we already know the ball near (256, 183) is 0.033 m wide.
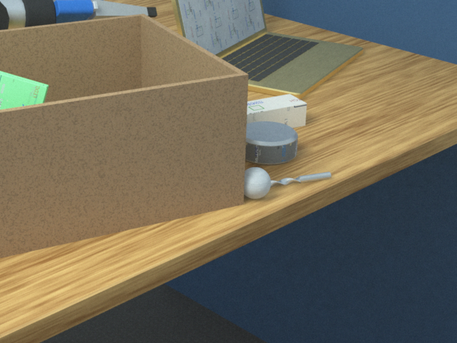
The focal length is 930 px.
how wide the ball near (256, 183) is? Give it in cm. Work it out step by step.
True span = 3.3 cm (from the question)
Answer: 3.3 cm
